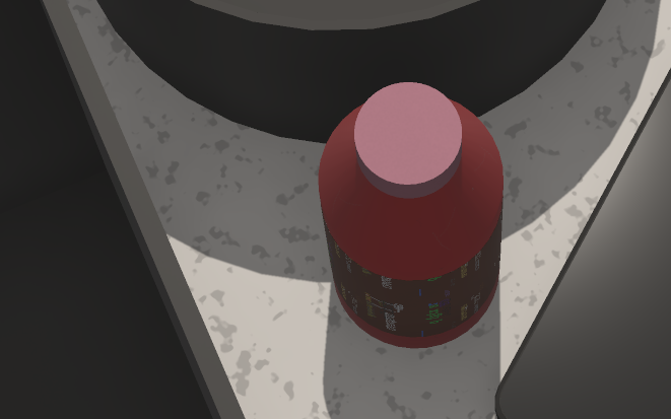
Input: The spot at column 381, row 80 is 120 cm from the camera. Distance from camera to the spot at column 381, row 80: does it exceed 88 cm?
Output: yes
